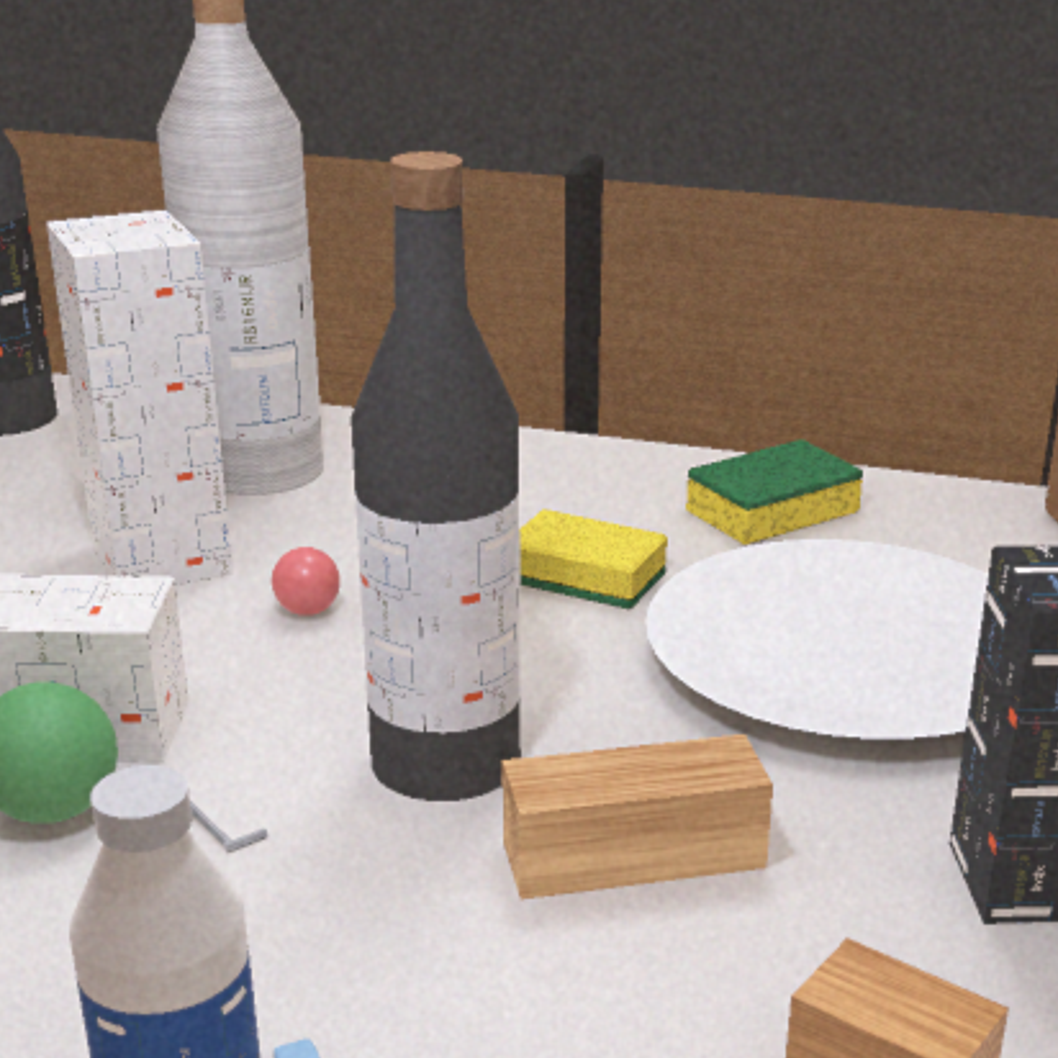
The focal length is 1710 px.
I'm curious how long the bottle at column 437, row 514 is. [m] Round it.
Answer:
0.3
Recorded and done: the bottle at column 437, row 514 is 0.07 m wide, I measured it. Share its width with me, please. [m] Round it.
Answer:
0.07
